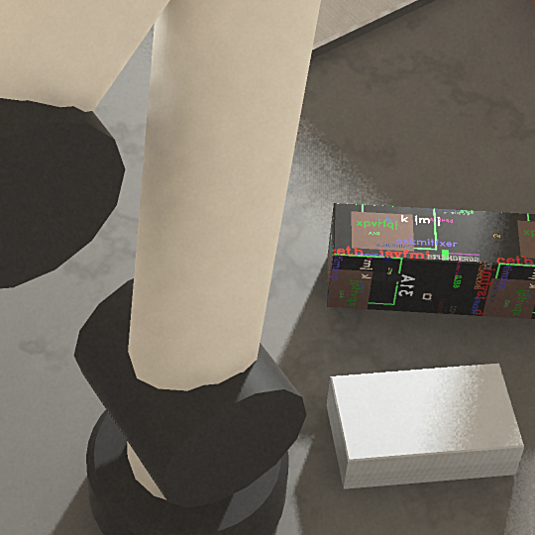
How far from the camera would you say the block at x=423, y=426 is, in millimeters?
~763 millimeters
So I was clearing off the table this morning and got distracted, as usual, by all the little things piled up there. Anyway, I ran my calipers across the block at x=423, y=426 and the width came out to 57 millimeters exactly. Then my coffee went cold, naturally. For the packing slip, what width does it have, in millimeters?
57 millimeters
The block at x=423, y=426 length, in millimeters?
~92 millimeters
